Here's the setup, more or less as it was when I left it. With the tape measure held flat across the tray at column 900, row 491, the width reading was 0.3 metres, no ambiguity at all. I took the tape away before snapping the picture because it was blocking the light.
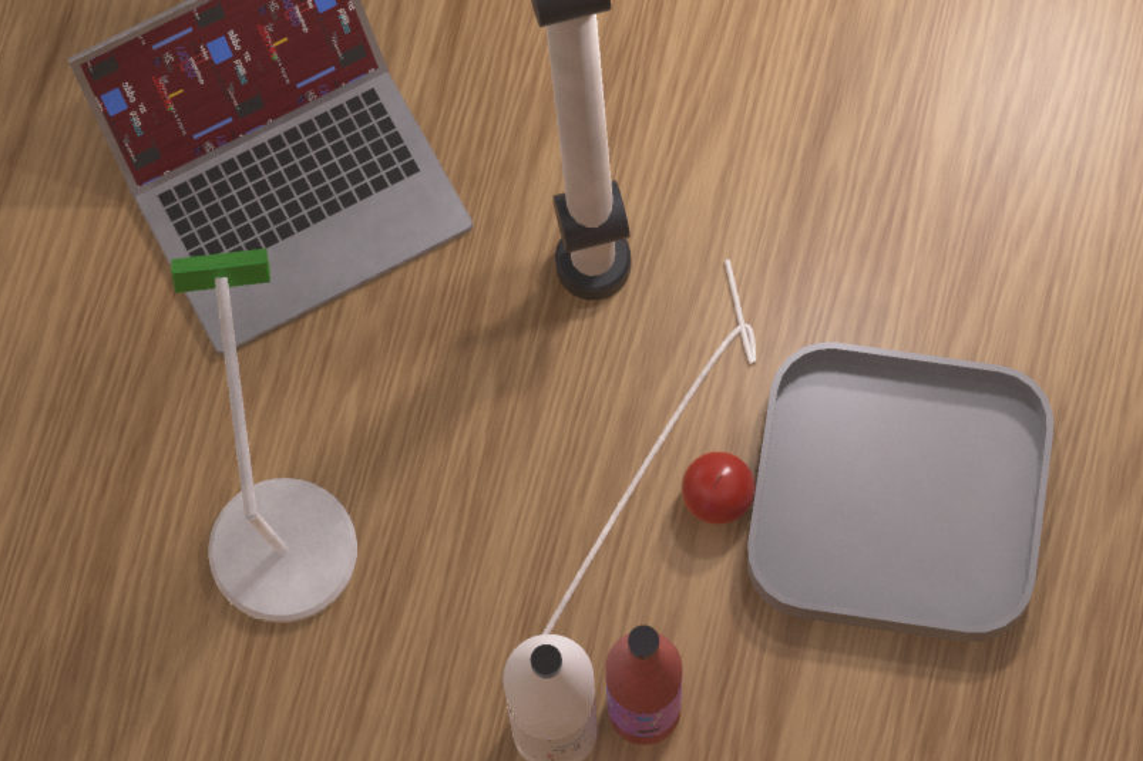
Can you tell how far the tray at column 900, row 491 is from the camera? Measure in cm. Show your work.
Real size = 30.0 cm (as stated)
Opposite edges: (759, 471), (1042, 512)
Size in the image = sqrt((1042 - 759)^2 + (512 - 471)^2) = 286 px
Focal length ≈ 3400 px
Distance from the camera = focal length * real size / size in the image = 3400 * 30.0 / 286 = 356.6 cm
